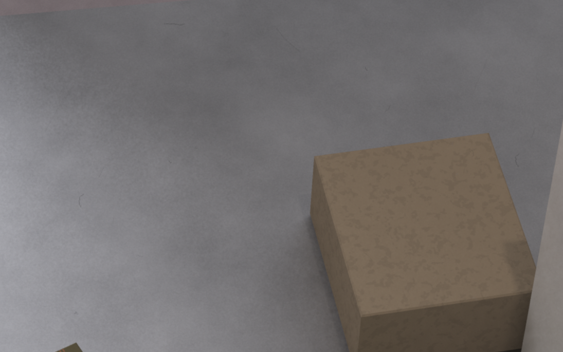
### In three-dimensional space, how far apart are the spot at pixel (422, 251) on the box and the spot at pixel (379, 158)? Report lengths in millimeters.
Somewhere around 58 millimetres.

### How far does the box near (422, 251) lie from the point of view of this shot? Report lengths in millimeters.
1175 millimetres.

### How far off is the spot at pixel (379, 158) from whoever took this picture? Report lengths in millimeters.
Around 1210 millimetres.

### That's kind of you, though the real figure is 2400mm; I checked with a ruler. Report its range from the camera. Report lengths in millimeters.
2400 millimetres, going by the figure you gave.

